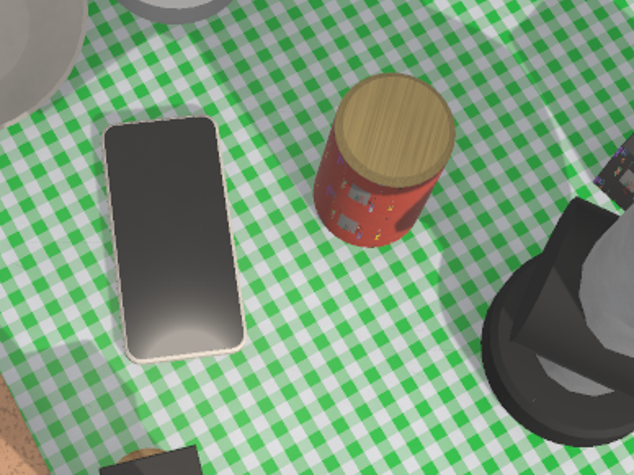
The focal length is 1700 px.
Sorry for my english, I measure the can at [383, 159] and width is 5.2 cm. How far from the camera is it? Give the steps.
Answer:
Actual size ≈ 5.2 cm (from the question)
Edge pixels: (326, 142), (438, 179)
Apparent size = √((438 − 326)² + (179 − 142)²) = 118 px
Depth = focal length × actual size ÷ apparent size = 1700 × 5.2 ÷ 118 = 74.9 cm
